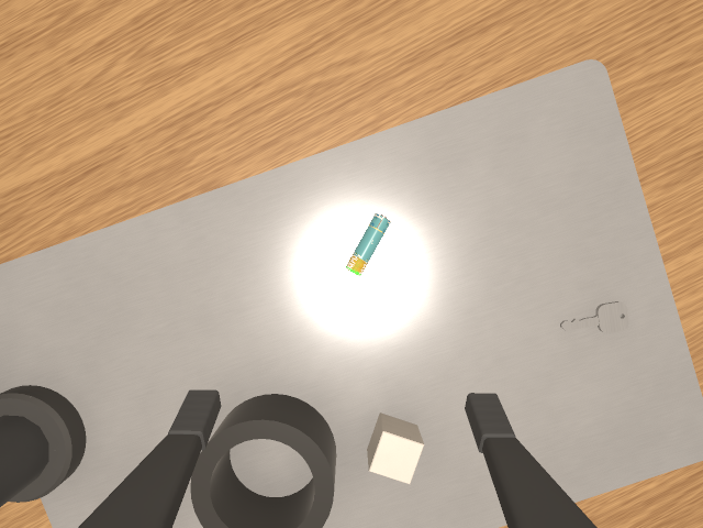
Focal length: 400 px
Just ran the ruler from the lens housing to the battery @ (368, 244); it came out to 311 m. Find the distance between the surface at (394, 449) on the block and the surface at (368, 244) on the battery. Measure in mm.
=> Roughly 157mm.
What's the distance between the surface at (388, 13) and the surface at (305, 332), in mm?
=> Roughly 263mm.
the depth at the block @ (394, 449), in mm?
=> Roughly 302mm.
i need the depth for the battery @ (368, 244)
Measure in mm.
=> 311 m can't be right. It looks like about 311mm.
